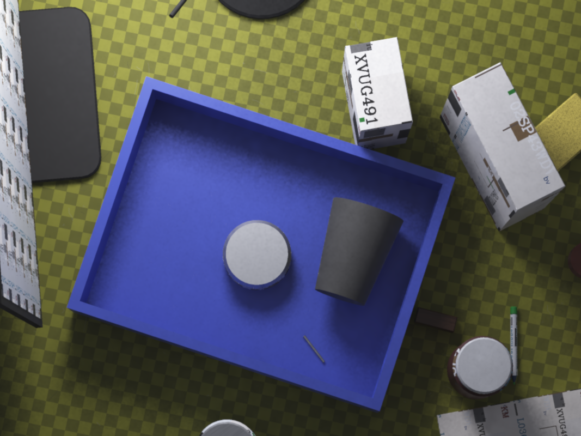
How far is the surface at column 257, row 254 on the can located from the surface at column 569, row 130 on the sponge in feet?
approximately 1.4 feet
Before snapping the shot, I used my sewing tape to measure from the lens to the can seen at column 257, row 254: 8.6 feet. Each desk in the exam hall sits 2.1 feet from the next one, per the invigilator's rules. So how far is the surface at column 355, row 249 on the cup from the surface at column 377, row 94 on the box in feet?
approximately 0.6 feet
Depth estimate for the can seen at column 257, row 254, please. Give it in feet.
8.6 feet
